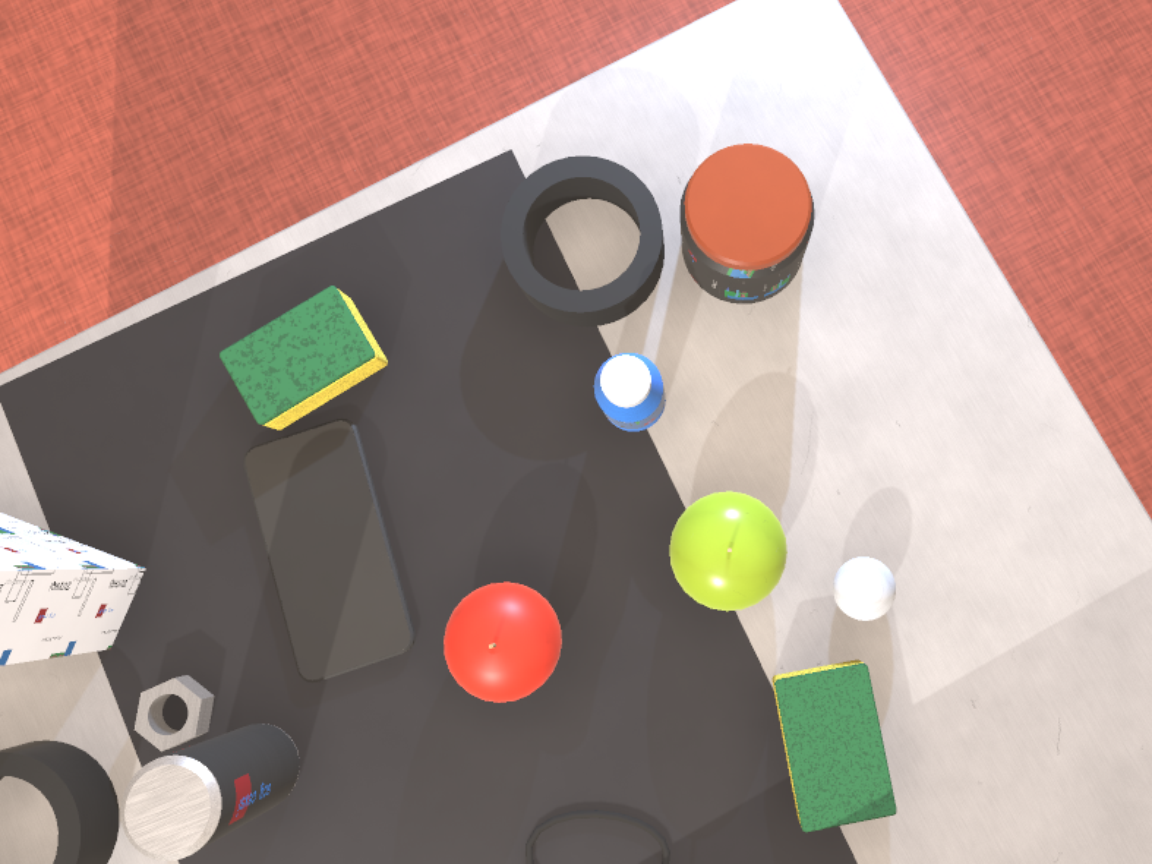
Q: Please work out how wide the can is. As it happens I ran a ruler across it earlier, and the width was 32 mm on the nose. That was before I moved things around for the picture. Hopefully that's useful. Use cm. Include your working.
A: Real span ≈ 3.2 cm, as given
There's nothing to calculate: the width is 3.2 cm.
